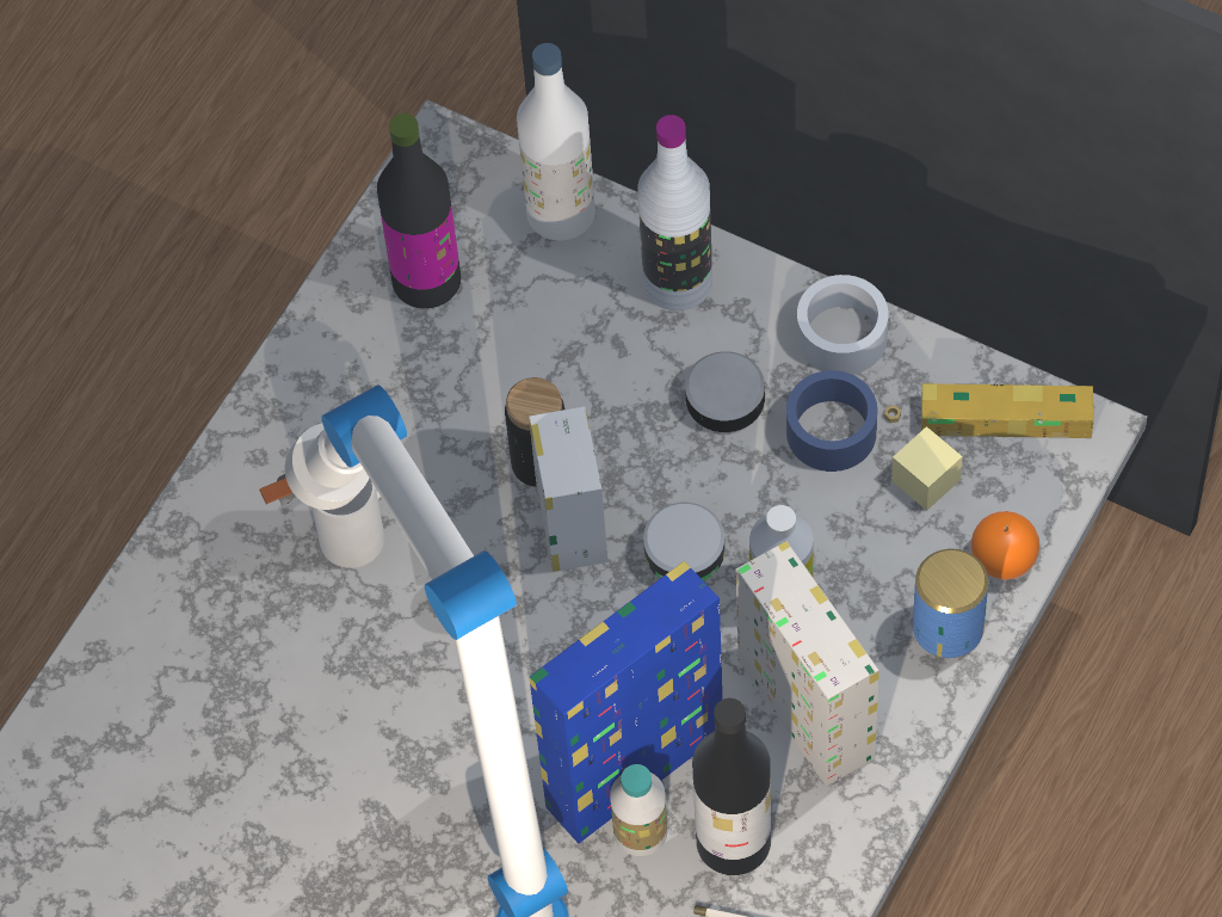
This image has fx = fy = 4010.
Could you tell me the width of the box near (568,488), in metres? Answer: 0.06 m
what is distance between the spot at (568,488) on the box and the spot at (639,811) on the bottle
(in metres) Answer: 0.34 m
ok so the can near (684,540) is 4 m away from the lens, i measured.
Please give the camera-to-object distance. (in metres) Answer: 4 m
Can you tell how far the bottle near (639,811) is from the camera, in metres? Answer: 3.79 m
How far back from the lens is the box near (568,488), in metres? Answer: 3.9 m
